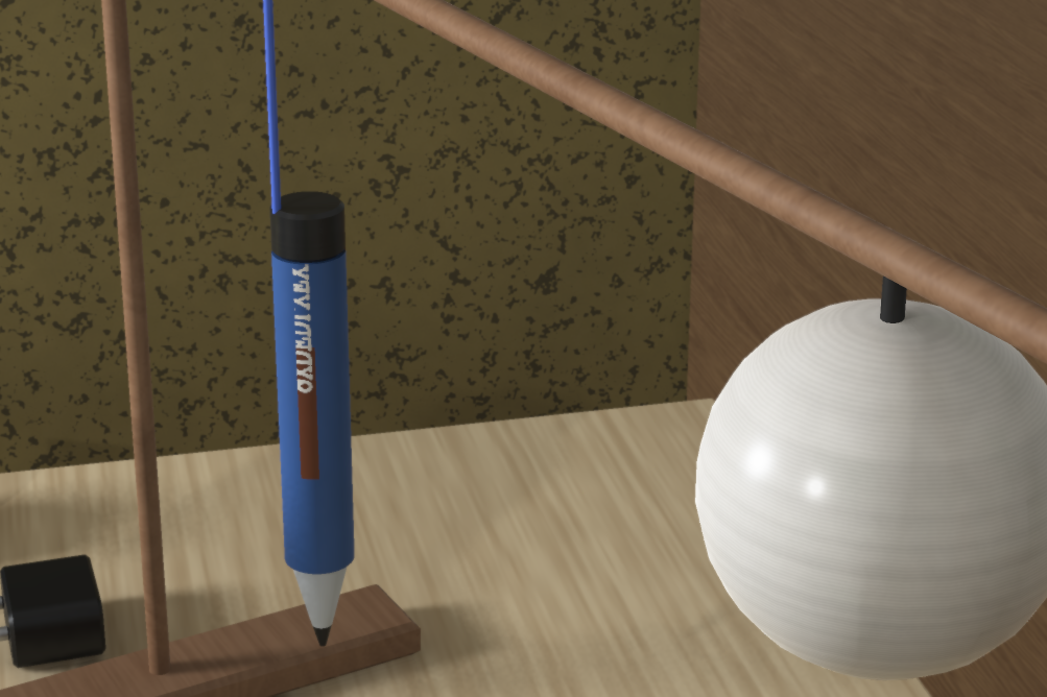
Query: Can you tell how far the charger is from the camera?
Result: 26.3 inches
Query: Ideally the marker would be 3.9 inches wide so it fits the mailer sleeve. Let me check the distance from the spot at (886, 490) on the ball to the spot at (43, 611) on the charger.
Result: 17.3 inches
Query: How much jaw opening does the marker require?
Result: 0.7 inches
